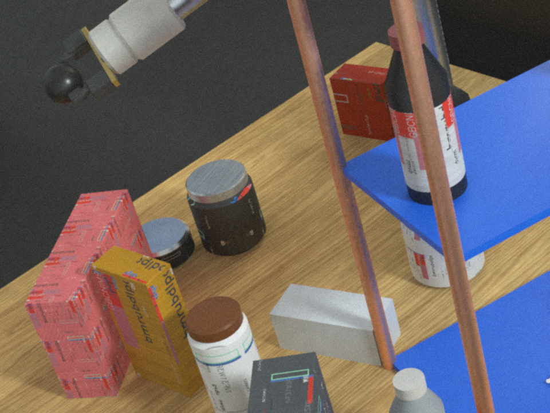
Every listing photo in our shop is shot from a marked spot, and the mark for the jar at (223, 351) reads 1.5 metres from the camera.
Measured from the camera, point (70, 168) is 3.79 metres away.
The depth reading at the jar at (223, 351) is 1.5 metres.
